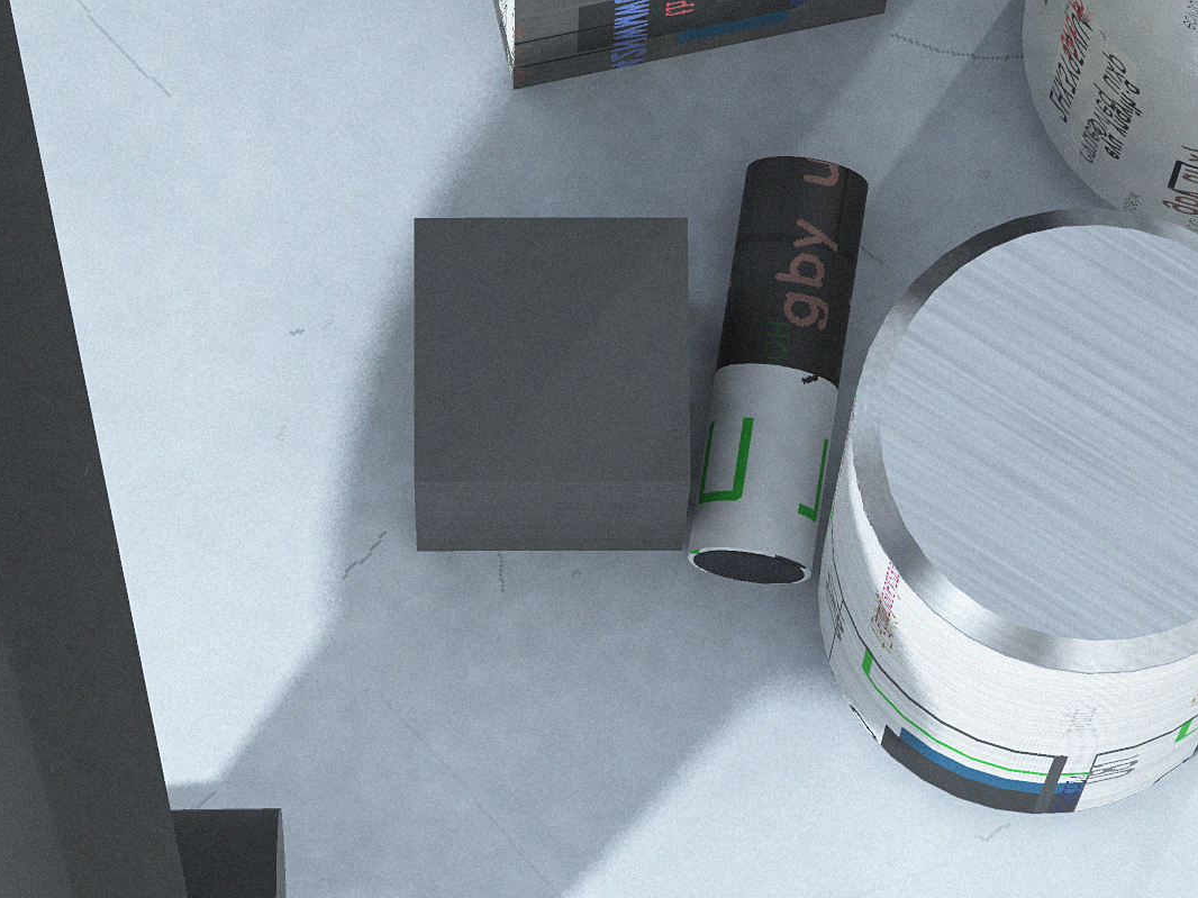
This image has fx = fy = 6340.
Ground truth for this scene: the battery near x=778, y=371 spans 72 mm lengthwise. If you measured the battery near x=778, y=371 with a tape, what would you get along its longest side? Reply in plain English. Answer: The true length of the battery near x=778, y=371, not its pixel size, is 72 mm.
